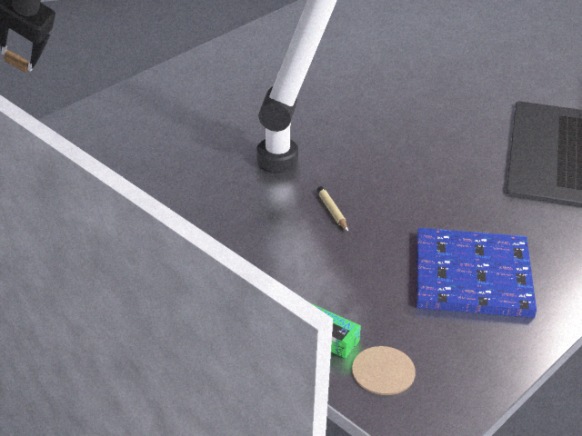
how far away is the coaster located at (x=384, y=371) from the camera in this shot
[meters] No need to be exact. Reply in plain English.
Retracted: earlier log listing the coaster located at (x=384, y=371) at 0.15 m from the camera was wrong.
Depth: 1.53 m.
